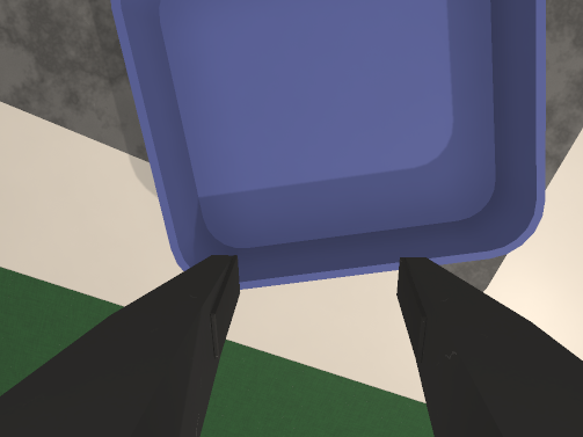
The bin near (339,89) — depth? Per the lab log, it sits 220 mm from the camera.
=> 220 mm
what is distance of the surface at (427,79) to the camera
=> 216 mm
